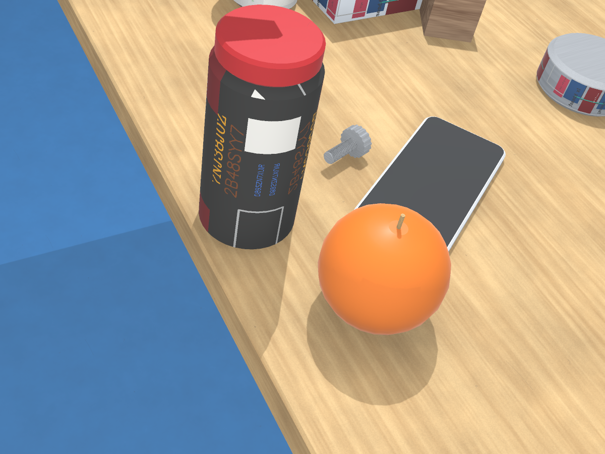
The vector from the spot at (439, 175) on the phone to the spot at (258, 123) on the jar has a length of 0.197 metres.
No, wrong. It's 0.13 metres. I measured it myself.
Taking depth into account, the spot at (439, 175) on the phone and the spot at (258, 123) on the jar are 0.13 metres apart.
